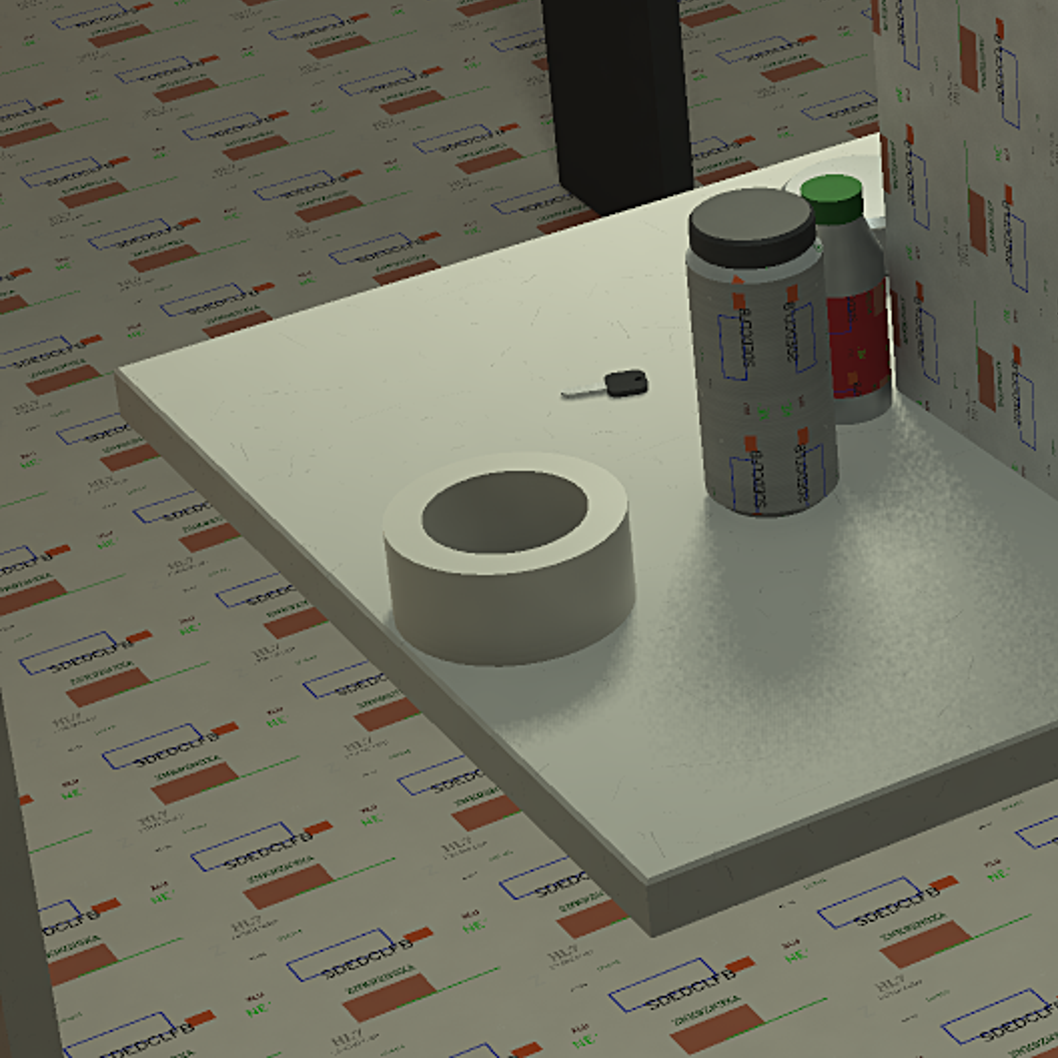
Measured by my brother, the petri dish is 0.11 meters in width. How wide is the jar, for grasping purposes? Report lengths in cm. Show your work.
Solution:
Depth: about 214.9 cm
Endpoints: (695, 358), (828, 347)
Span in pixels = sqrt((828 - 695)^2 + (358 - 347)^2) = 133 px
Focal length: about 4620 px
True span = depth * span in pixels / focal length = 214.9 * 133 / 4620 = 6.2 cm
